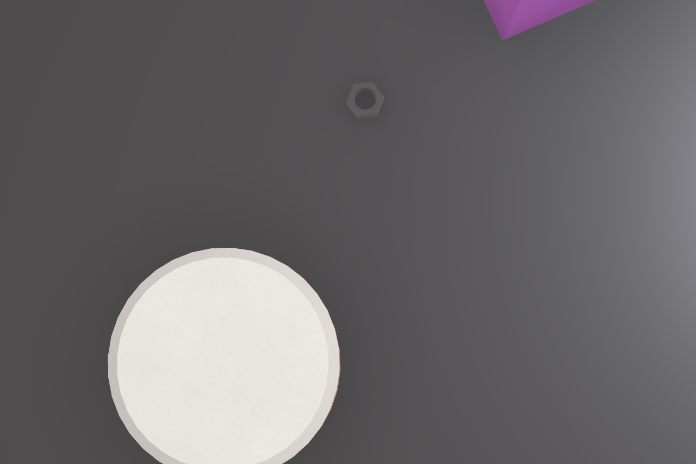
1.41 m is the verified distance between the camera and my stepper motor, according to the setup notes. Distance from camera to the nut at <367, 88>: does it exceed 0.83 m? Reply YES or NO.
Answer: NO
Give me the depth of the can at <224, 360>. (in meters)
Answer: ~0.48 m
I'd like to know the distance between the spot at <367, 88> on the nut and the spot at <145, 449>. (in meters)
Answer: ~0.16 m
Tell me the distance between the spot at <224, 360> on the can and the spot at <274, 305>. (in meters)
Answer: ~0.03 m
